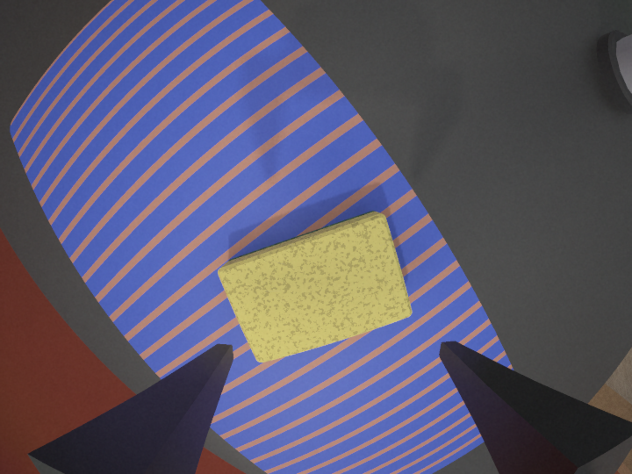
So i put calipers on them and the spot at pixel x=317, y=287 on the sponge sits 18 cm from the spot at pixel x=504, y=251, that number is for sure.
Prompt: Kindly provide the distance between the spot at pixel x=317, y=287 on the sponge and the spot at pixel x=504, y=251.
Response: 18 cm

